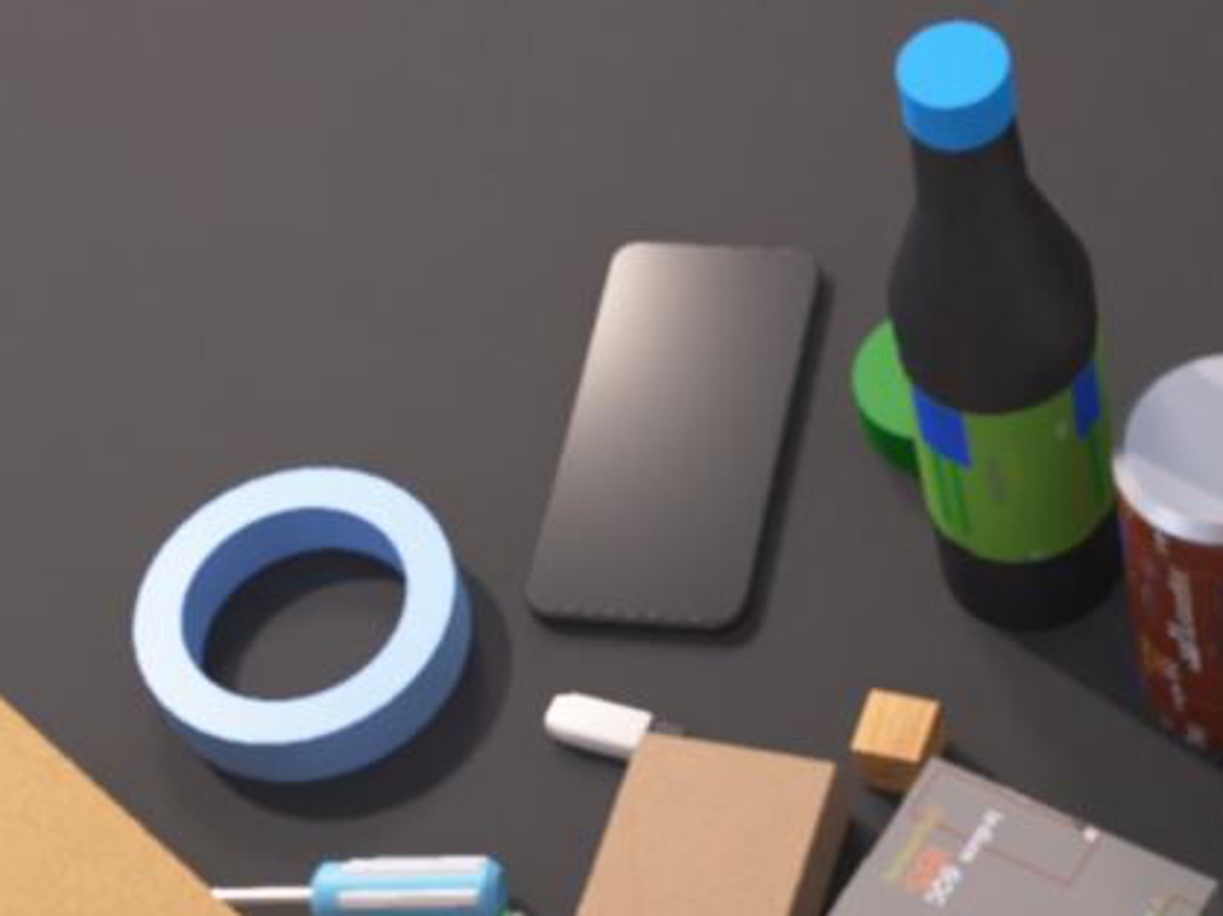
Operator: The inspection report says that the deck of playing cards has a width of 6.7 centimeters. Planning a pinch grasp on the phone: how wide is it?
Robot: about 7.5 centimeters
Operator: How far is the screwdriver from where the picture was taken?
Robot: about 109.2 centimeters
